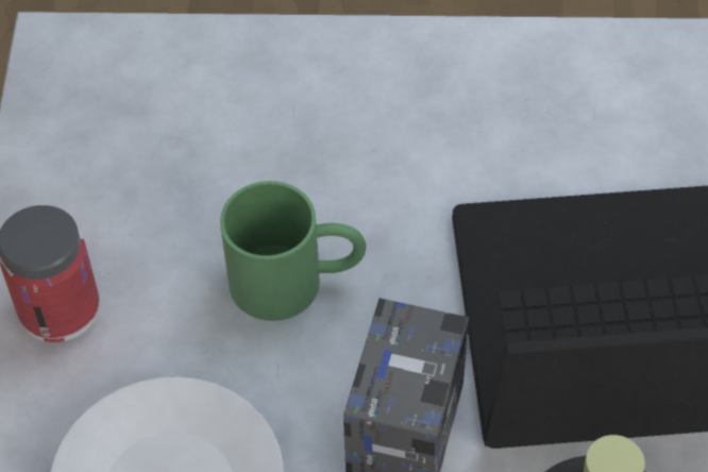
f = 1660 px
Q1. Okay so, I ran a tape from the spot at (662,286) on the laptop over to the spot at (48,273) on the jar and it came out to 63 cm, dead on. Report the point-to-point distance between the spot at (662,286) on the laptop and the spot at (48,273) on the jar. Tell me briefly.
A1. The stated value is 63 cm.

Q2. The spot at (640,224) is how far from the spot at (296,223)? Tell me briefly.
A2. It comes to 37 cm.

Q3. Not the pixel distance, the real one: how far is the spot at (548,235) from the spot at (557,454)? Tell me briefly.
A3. It comes to 25.3 cm.

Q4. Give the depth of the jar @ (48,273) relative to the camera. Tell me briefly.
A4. Depth: 161.5 cm.

